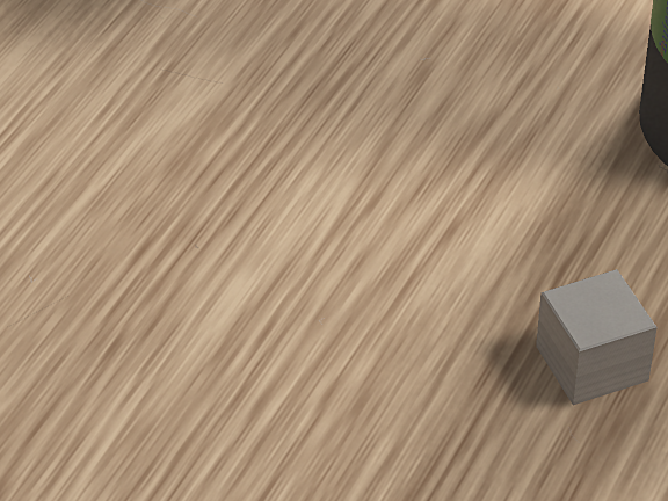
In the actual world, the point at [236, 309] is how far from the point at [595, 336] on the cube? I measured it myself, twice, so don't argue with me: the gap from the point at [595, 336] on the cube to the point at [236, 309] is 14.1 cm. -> 14.1 cm
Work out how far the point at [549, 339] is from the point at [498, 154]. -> approximately 11.5 cm
